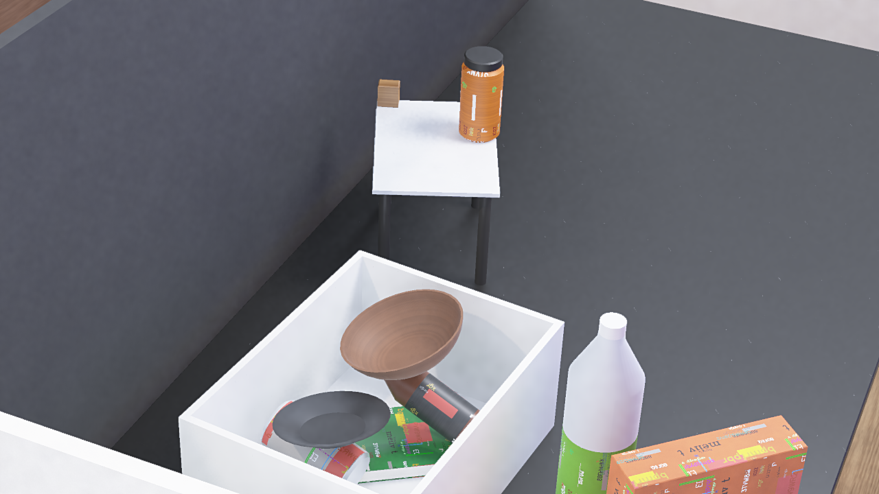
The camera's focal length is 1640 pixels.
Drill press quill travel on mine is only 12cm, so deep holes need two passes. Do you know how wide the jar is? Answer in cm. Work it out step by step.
Distance ≈ 236.4 cm
Edges: (461, 93), (501, 95)
Size in the image = √((501 - 461)² + (95 - 93)²) = 40 px
Real size = distance · size in the image / focal length = 236.4 · 40 / 1640 = 5.8 cm
